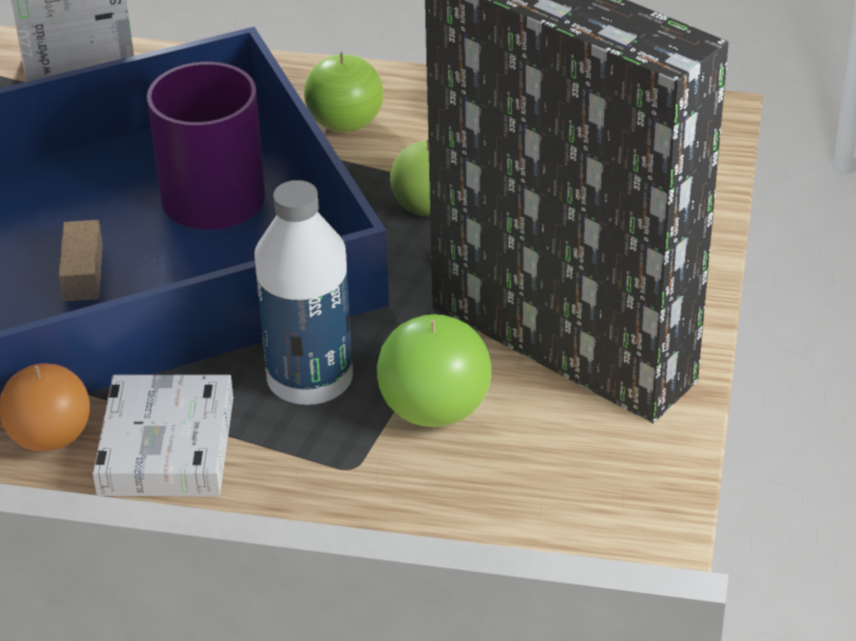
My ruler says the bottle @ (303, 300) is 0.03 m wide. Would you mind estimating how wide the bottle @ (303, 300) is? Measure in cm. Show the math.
Physical size = 3.0 cm (from the question)
So the width is 3.0 cm.
